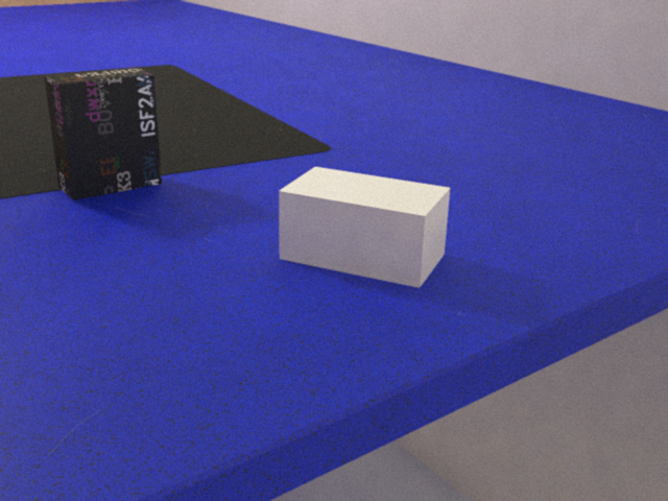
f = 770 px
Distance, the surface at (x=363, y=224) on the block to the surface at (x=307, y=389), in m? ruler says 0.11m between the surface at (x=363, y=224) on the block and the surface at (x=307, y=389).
0.11m
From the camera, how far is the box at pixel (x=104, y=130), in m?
Approximately 0.479m
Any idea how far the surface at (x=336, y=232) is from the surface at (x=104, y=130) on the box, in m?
Approximately 0.181m
